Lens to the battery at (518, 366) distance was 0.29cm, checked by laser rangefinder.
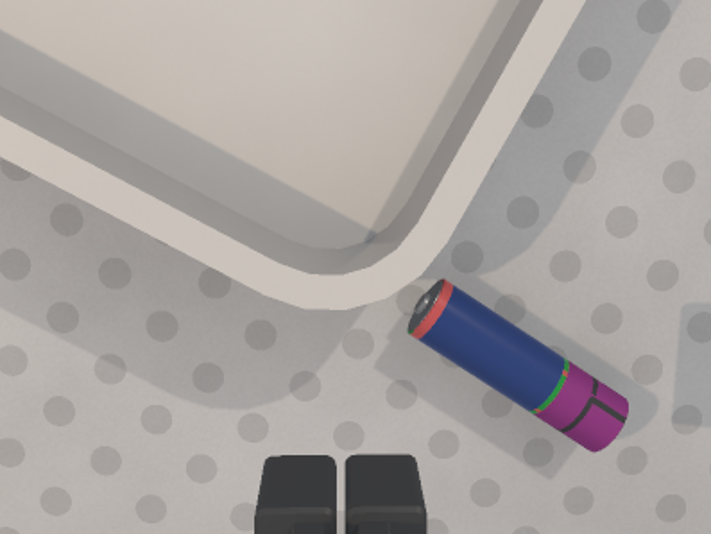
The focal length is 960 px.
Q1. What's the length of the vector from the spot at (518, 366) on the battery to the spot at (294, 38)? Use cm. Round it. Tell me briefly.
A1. 8cm

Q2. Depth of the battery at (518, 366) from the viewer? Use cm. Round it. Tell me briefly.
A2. About 20cm, going by the photo. Is 0.29cm a typo?

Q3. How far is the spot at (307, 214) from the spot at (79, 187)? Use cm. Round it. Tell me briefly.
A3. Roughly 5cm in a straight line.

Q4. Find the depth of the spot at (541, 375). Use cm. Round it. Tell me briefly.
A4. Looks like 20cm.

